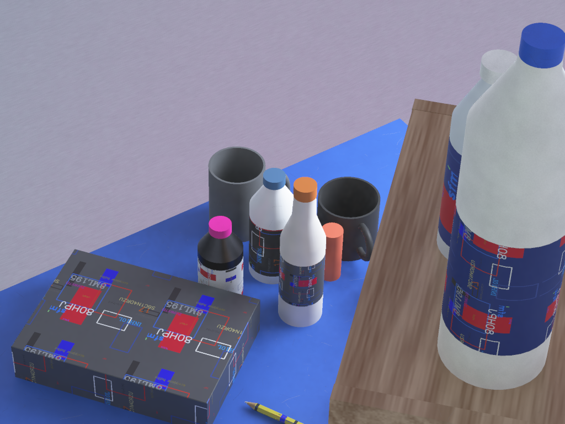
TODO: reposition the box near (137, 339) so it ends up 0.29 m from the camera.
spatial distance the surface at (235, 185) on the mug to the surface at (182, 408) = 0.35 m.
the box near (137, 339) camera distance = 2.01 m.
